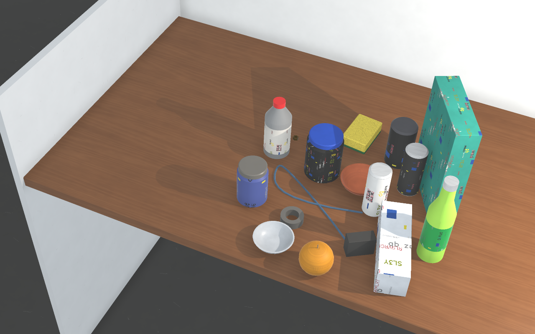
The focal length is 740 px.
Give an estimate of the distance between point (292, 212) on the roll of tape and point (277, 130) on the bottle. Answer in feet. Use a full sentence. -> The vector from point (292, 212) on the roll of tape to point (277, 130) on the bottle has a length of 0.7ft.
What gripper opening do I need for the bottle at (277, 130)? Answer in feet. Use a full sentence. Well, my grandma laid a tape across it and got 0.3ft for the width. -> The span of the bottle at (277, 130) from edge to edge is 0.3ft.
